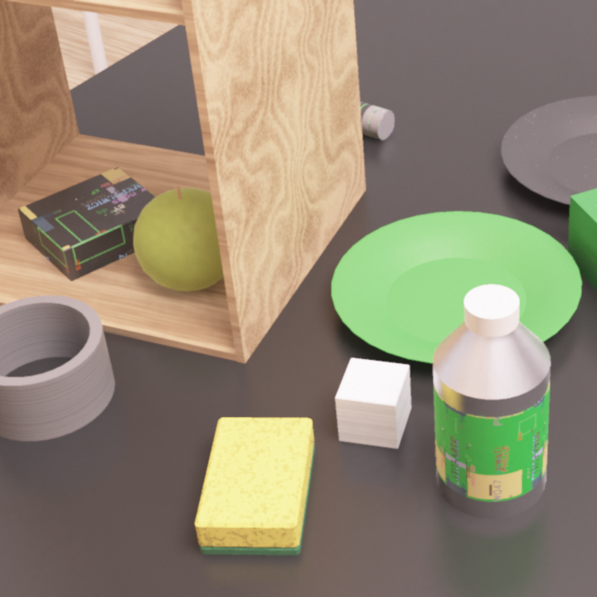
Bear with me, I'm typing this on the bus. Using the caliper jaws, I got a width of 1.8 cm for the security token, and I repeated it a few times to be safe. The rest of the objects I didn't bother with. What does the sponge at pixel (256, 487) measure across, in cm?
Close to 6.2 cm.
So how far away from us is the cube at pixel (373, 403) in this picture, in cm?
The depth is 81.5 cm.
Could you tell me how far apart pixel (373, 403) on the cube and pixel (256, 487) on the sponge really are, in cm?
roughly 9 cm
